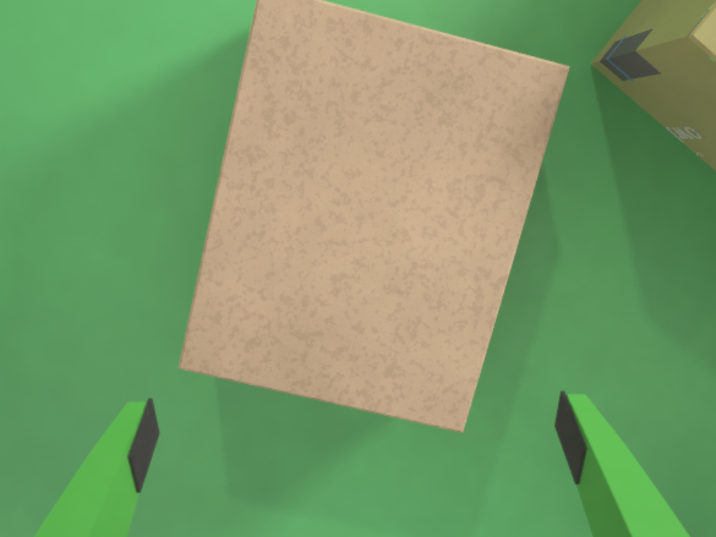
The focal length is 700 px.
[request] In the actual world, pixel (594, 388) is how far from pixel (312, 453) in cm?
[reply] The 3D distance between pixel (594, 388) and pixel (312, 453) comes to 10.9 centimetres.
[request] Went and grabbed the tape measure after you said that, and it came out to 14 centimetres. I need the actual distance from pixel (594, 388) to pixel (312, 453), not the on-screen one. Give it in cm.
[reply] The Euclidean distance from pixel (594, 388) to pixel (312, 453) measures 14 centimetres.
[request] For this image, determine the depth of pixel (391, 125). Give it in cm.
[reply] In camera coordinates, pixel (391, 125) has a depth of 25.1 centimetres.
